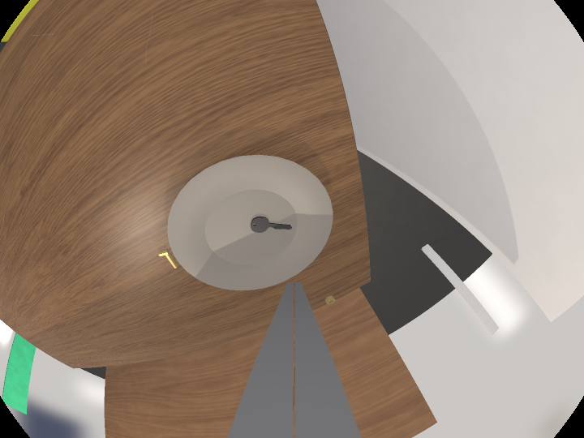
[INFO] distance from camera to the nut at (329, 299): 44.5 centimeters
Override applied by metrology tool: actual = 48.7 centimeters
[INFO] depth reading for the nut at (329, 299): 48.7 centimeters
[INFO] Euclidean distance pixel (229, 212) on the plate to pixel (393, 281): 244 centimeters
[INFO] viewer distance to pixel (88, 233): 22.2 centimeters
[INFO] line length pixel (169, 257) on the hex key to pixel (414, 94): 73.7 centimeters
